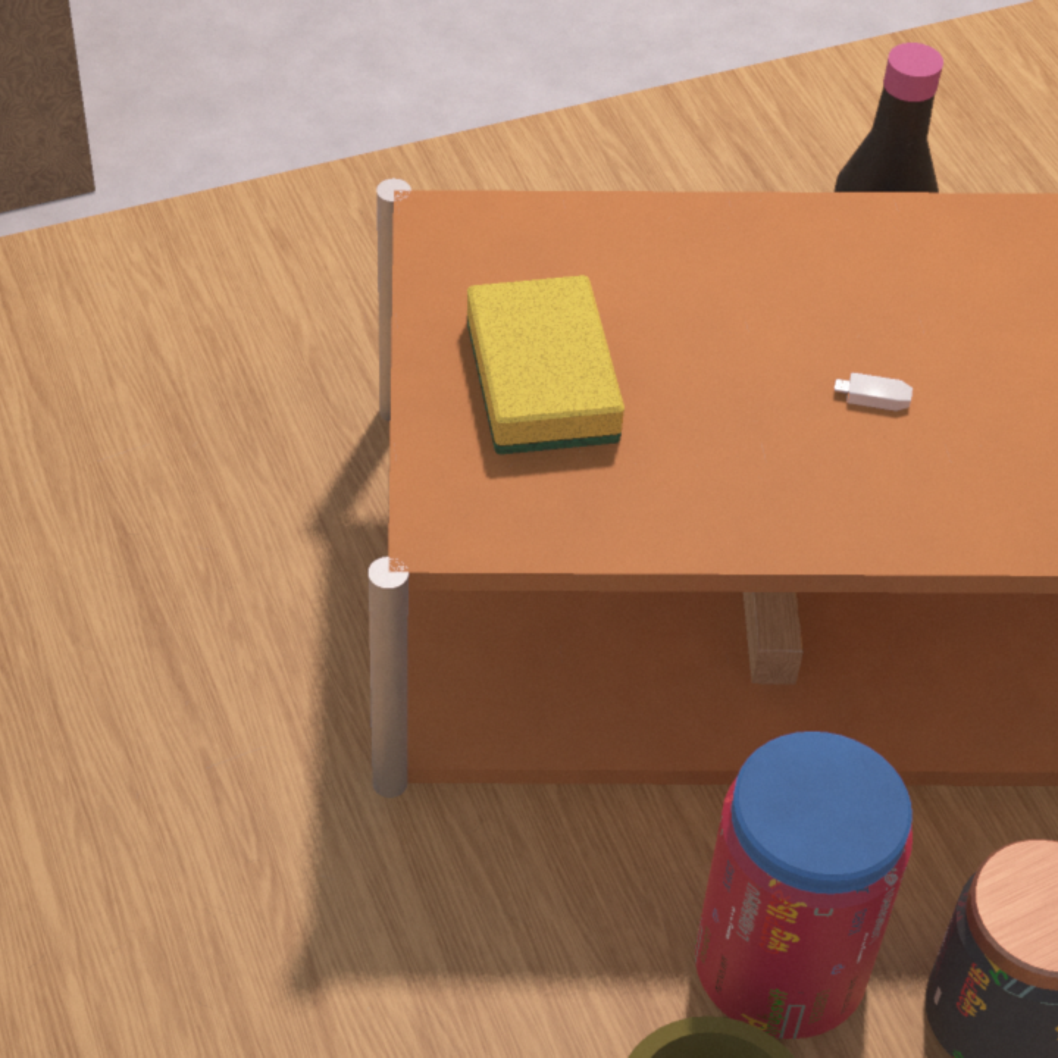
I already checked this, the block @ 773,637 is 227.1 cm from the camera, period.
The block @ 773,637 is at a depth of 227.1 cm.
